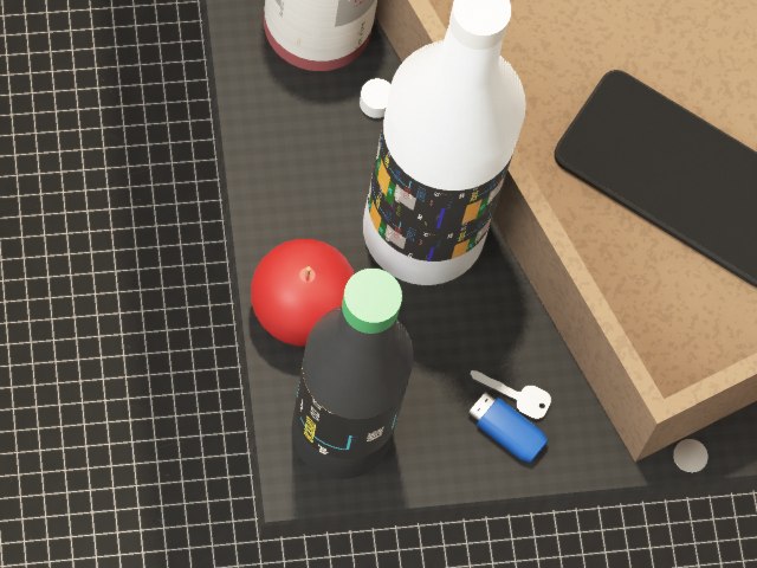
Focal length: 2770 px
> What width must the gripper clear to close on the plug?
Approximately 0.02 m.
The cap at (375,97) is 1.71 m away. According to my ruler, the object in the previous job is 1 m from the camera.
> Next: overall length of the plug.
0.05 m.
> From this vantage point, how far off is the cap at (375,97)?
Depth: 1.71 m.
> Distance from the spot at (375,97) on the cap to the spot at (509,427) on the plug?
0.23 m
